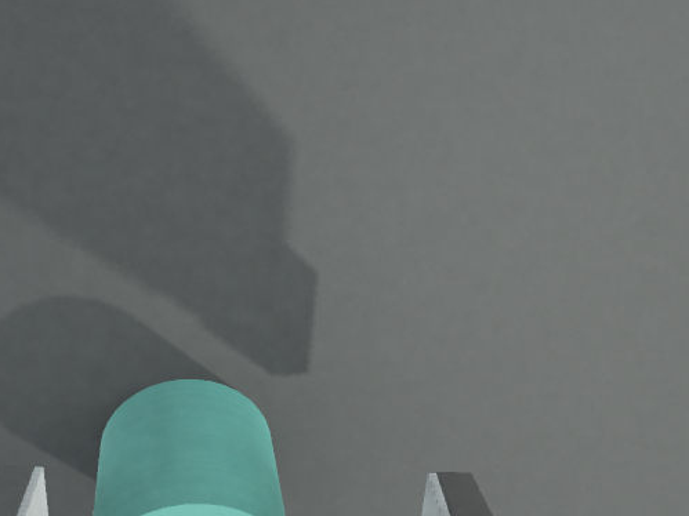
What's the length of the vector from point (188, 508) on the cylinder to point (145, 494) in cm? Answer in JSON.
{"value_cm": 0.7}
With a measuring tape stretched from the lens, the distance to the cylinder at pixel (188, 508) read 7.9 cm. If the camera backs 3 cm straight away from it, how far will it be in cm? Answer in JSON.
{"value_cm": 10.9}
